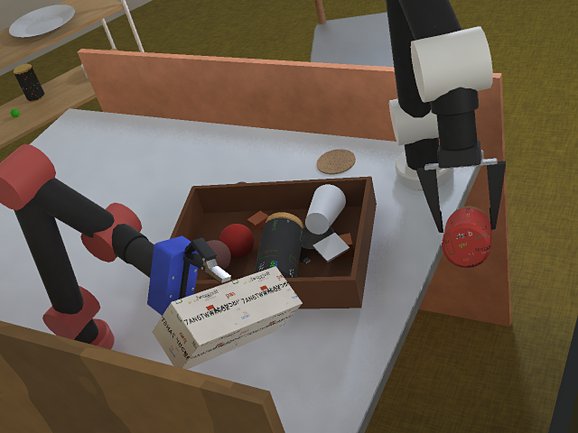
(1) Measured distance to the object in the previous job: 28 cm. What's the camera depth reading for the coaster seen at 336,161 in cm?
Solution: 179.5 centimetres.
